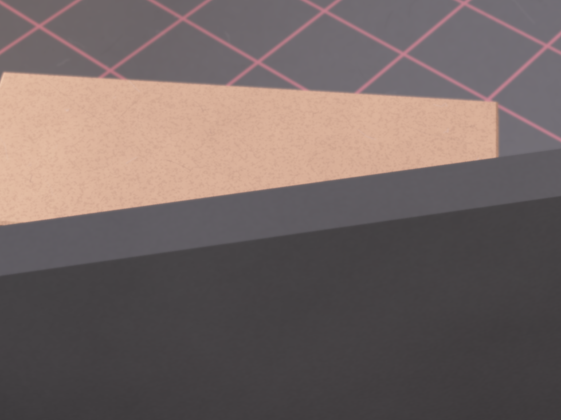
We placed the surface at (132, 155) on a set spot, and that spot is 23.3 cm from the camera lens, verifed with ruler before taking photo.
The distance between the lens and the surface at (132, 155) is 23.3 cm.
